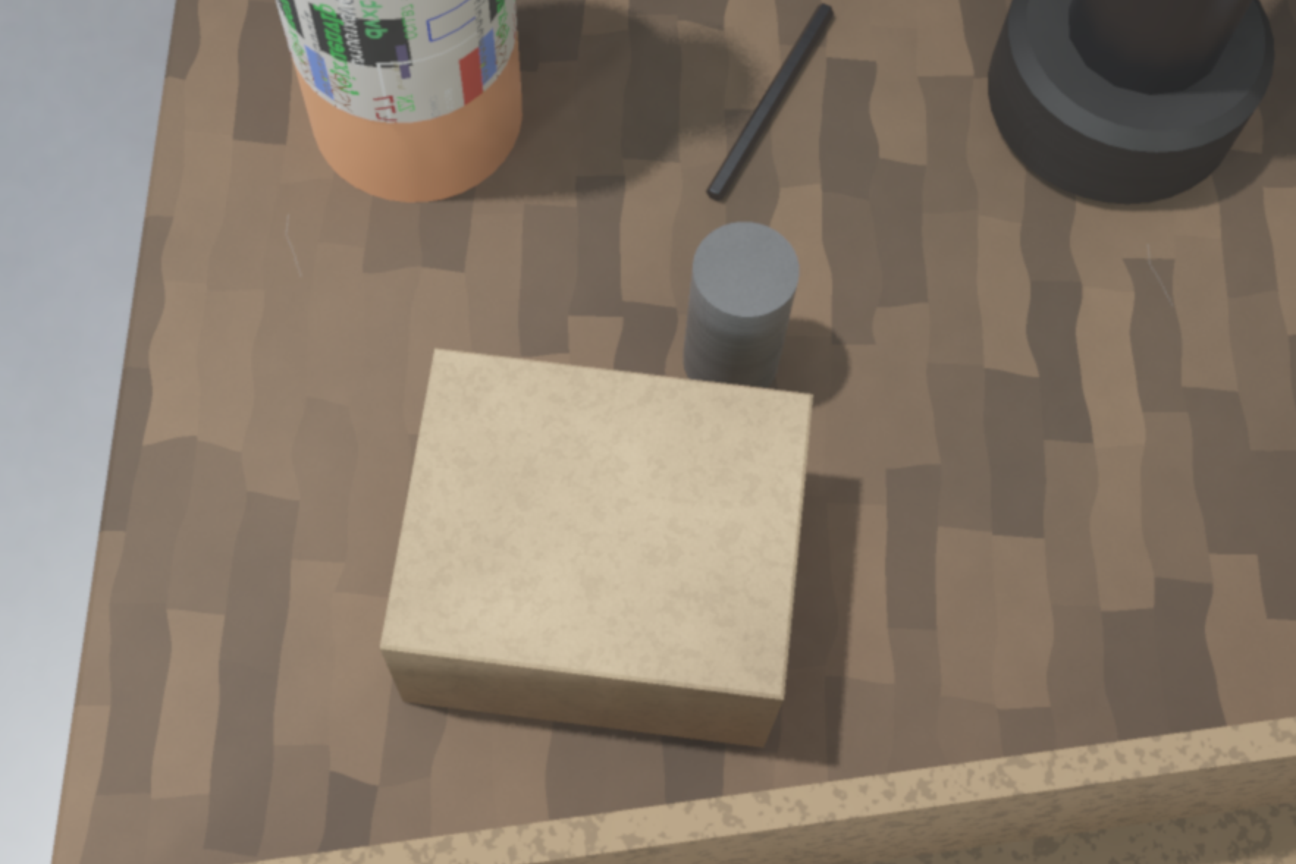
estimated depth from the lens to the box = 392 millimeters
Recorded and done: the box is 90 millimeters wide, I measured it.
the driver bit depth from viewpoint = 488 millimeters
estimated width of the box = 90 millimeters
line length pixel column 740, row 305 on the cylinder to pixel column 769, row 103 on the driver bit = 101 millimeters
